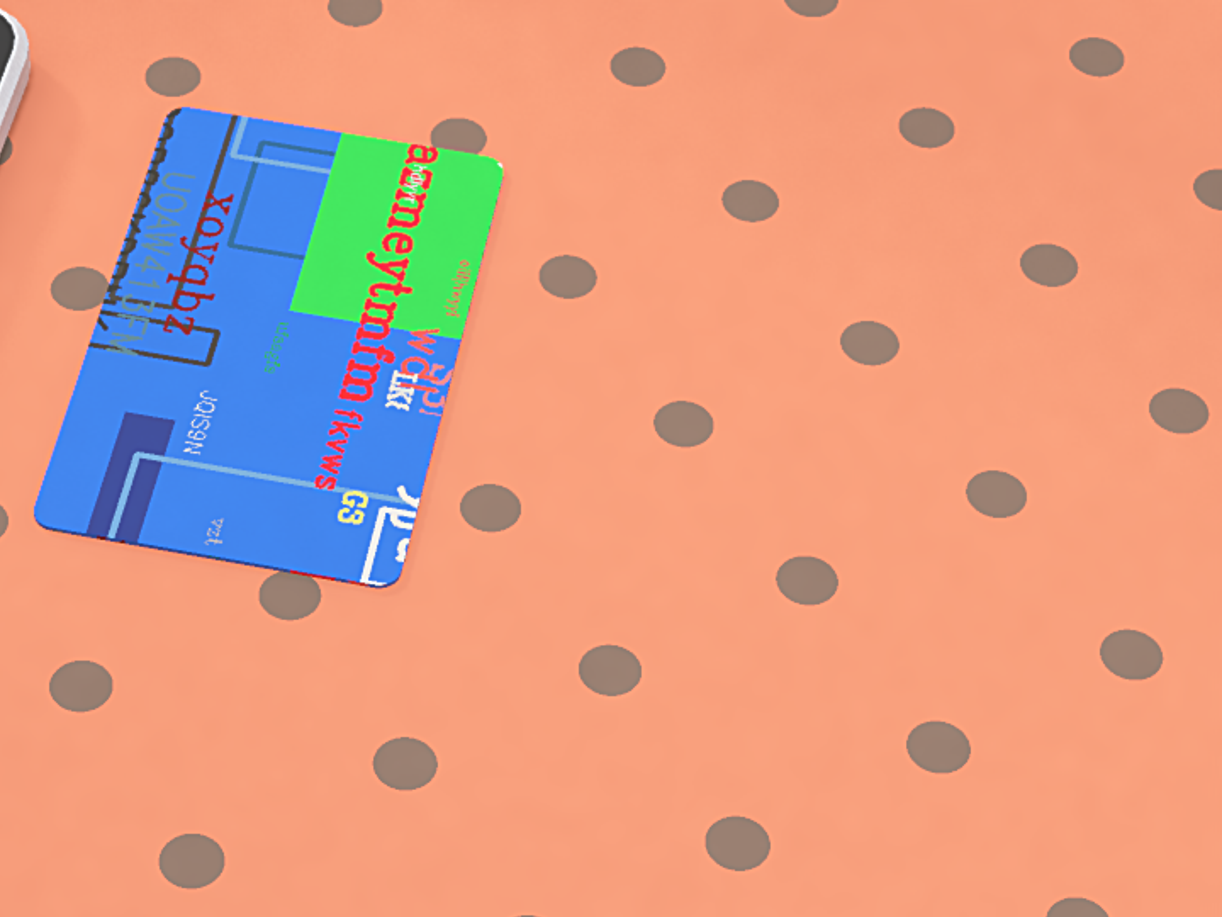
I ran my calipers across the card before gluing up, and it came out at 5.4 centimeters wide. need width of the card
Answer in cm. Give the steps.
Actual span = 5.4 cm (given)
So the width is 5.4 cm.
